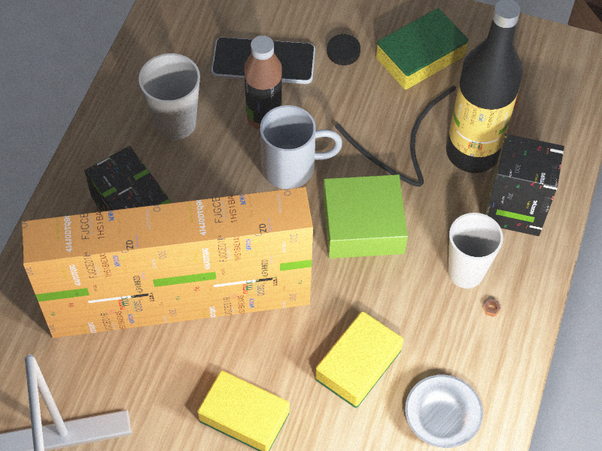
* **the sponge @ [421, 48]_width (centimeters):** 8
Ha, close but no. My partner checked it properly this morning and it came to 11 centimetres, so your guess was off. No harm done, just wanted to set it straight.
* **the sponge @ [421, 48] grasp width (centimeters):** 11
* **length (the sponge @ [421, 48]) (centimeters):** 16
